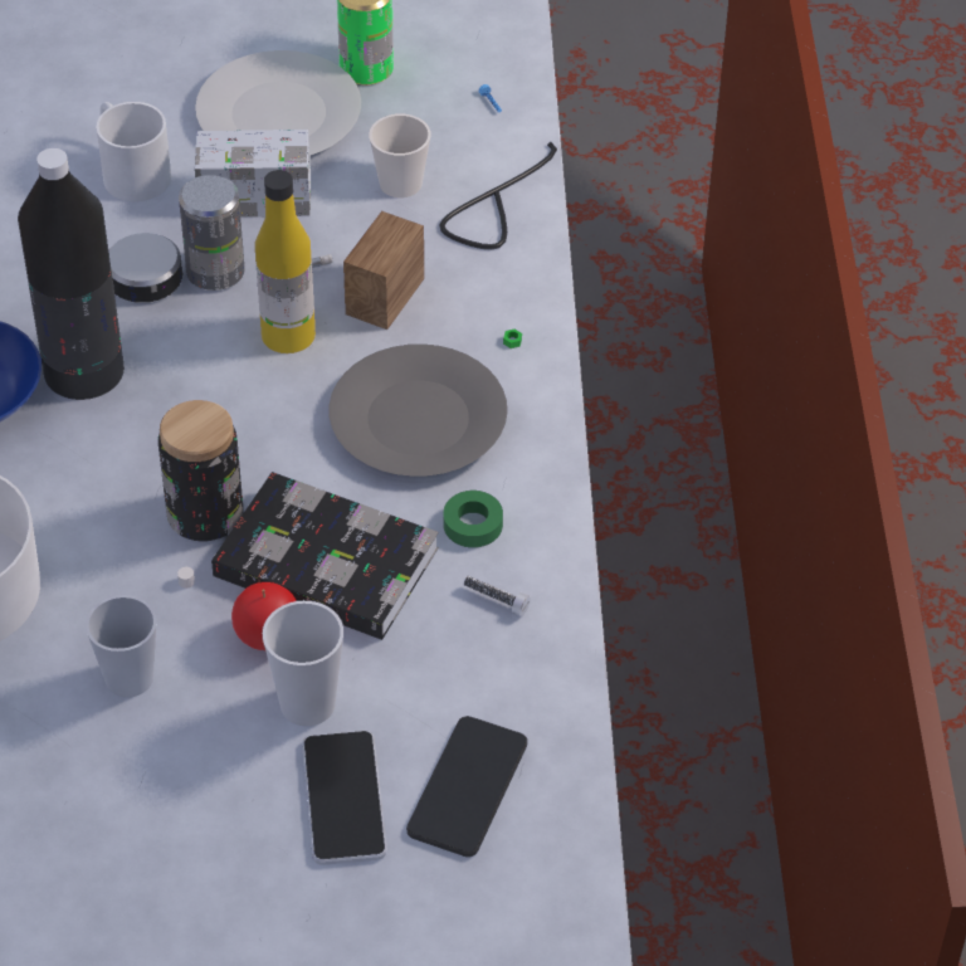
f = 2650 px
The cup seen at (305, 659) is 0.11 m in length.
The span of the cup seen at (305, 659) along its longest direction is 0.11 m.
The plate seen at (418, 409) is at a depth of 2.54 m.
